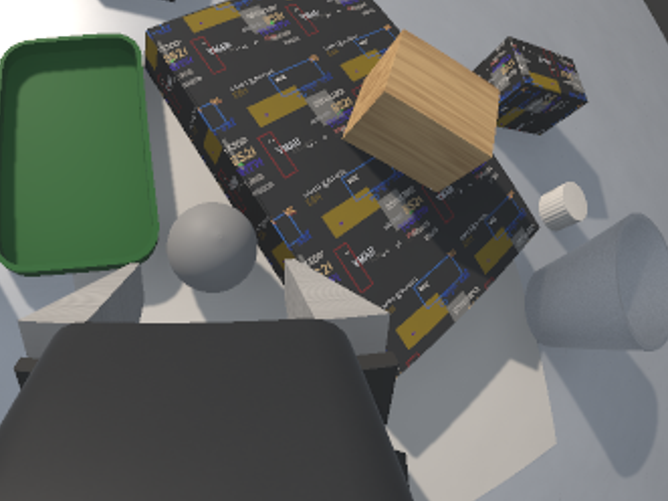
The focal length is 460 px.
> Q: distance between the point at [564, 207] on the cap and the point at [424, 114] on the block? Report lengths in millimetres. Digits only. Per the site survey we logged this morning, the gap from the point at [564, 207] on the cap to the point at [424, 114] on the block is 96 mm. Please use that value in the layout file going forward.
96
